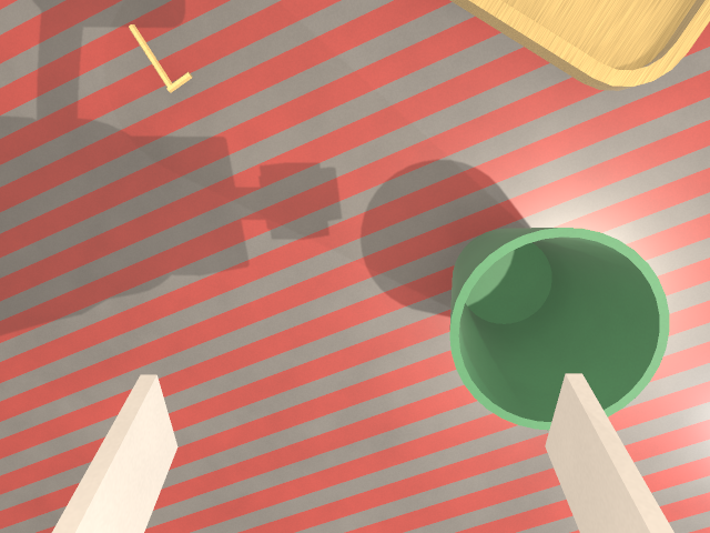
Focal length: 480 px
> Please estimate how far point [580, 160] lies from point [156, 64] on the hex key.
About 195 mm.
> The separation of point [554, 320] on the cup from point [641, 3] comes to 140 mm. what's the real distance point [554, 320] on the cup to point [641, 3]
140 mm.
